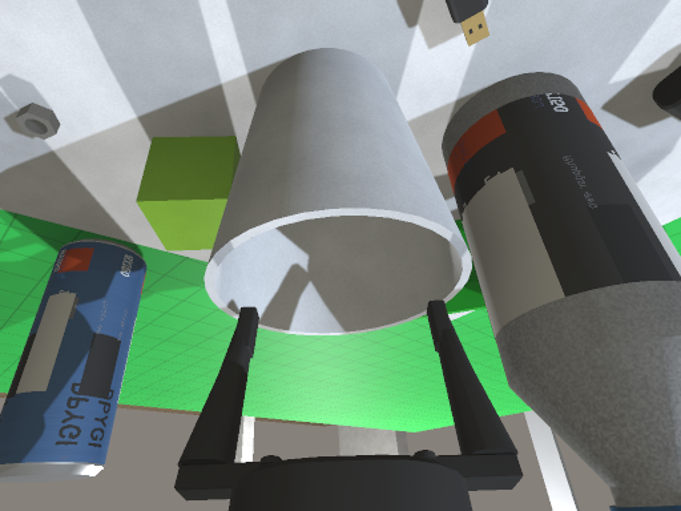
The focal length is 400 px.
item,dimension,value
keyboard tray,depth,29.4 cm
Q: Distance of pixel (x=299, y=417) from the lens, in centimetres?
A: 83.4 cm.
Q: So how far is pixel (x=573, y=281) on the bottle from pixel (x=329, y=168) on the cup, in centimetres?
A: 8.5 cm.
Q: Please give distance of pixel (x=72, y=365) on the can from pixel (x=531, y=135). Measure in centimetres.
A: 24.9 cm.
